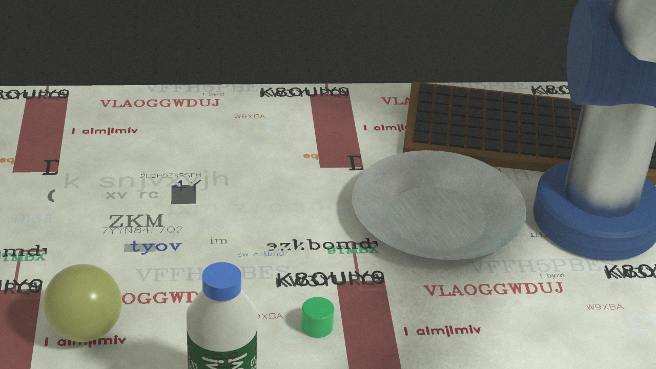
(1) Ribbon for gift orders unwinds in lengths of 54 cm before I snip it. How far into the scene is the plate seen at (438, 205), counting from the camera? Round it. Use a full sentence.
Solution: The camera sees the plate seen at (438, 205) at a depth of 121 cm.
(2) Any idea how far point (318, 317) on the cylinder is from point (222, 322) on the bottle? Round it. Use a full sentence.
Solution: A string stretched from point (318, 317) on the cylinder to point (222, 322) on the bottle would measure 15 cm.
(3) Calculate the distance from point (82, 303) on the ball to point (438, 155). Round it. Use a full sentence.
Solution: Measured point to point, point (82, 303) on the ball and point (438, 155) are 42 cm apart.
